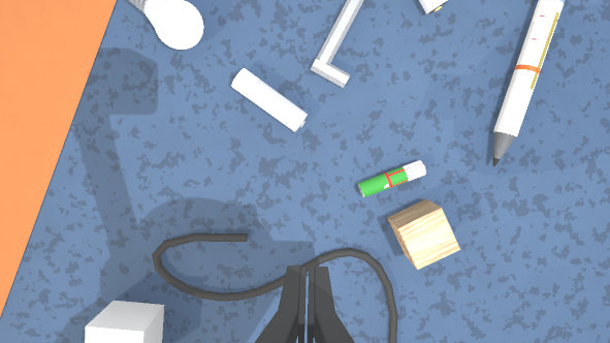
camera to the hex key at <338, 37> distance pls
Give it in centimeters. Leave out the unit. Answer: 23.7
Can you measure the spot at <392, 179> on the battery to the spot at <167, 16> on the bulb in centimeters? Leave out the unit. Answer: 16.7
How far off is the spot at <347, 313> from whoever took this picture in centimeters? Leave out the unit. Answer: 26.7
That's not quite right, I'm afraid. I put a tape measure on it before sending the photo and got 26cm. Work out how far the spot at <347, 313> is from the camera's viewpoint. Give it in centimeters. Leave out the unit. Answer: 26
